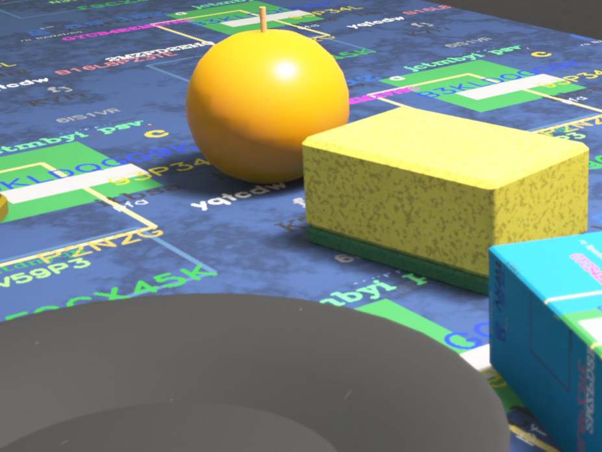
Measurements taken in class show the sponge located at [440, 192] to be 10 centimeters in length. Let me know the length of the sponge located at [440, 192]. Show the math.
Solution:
Physical size = 10.0 cm, as given
Answer: 10.0 cm
